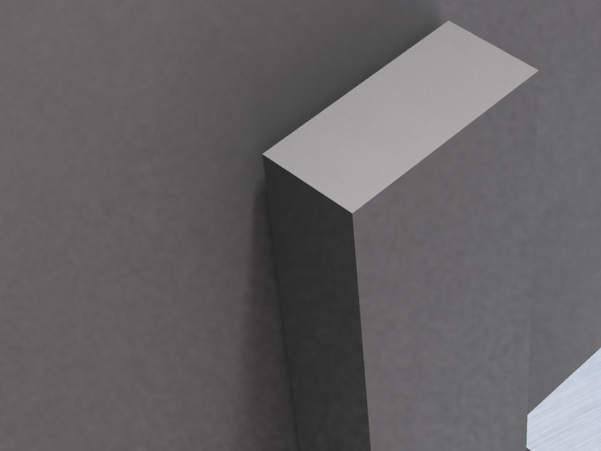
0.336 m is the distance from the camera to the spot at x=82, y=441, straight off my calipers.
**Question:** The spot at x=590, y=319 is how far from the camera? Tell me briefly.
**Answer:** Depth: 0.491 m.

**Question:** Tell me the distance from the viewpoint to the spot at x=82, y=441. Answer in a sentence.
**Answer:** The depth is 0.336 m.

